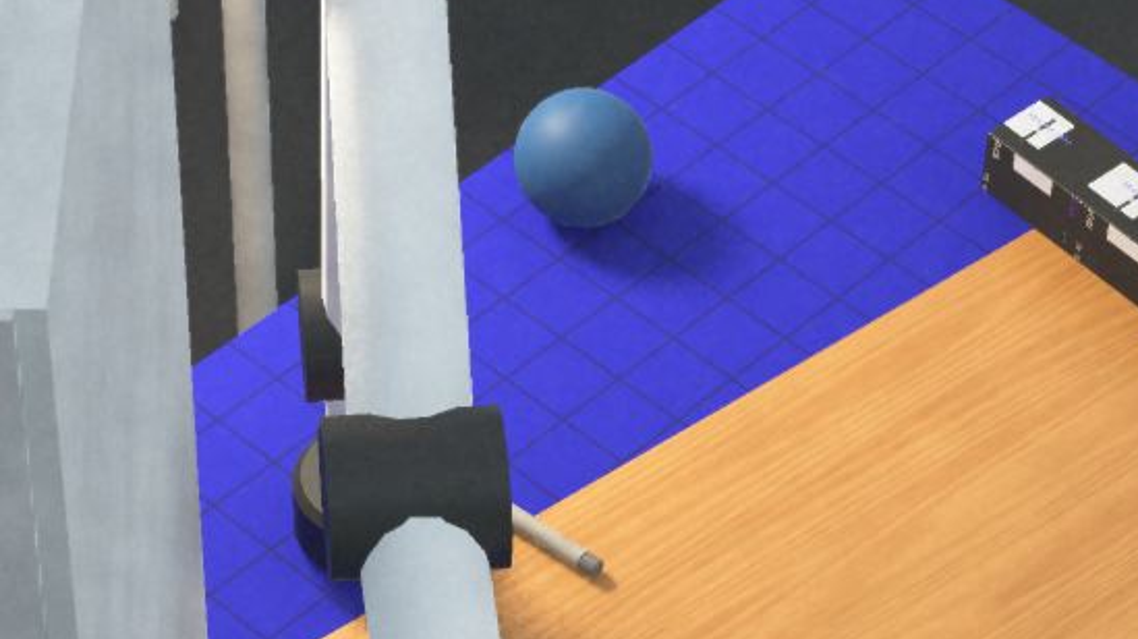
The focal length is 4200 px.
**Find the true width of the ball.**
0.07 m

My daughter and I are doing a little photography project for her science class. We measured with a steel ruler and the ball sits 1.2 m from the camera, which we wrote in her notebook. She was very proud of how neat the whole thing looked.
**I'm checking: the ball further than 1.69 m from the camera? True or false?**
False

